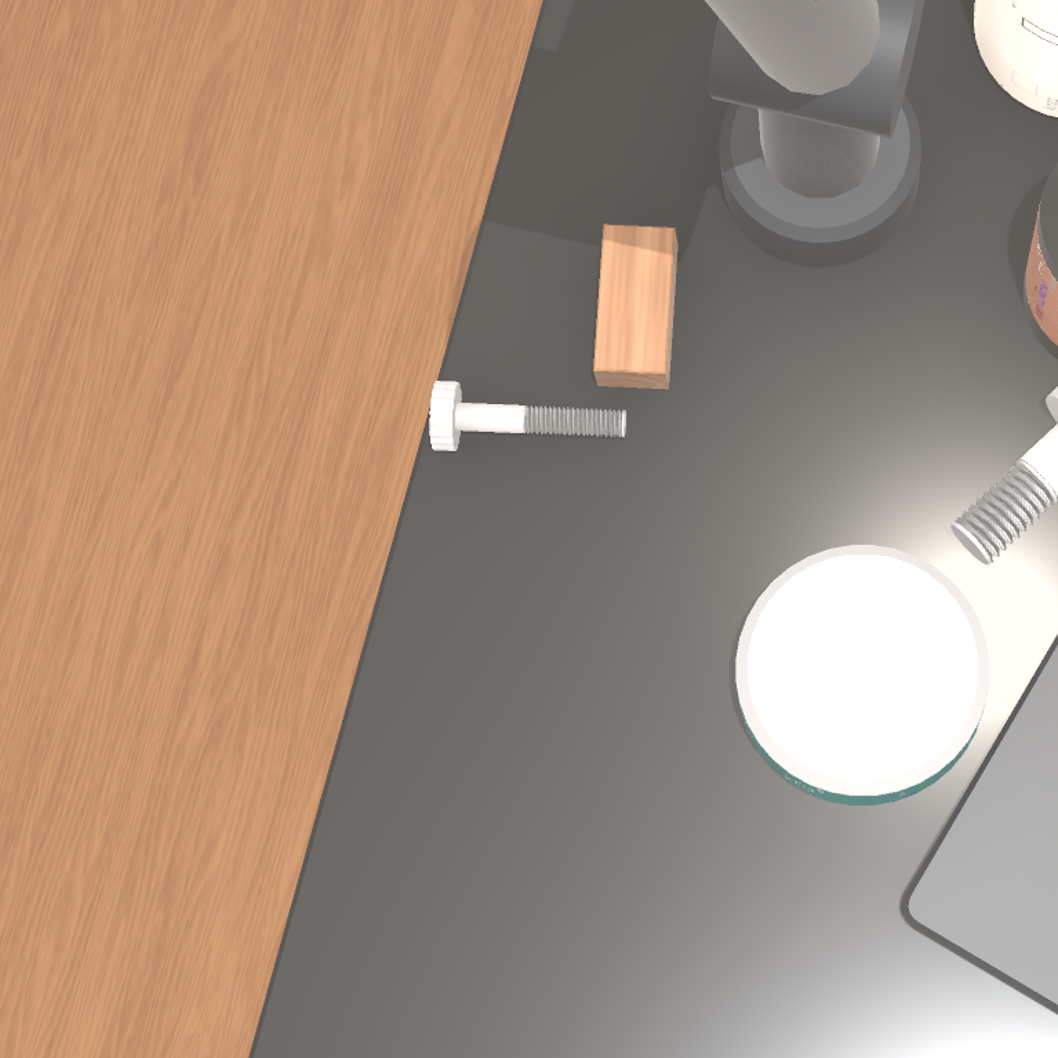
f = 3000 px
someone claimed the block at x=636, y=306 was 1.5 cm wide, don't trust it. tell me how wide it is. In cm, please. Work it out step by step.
Depth ~ 103.9 cm
Edges: (597, 304), (673, 309)
Size in pixels = sqrt((673 - 597)**2 + (309 - 304)**2) = 76 px
Actual size = depth * size in pixels / focal length = 103.9 * 76 / 3000 = 2.6 cm
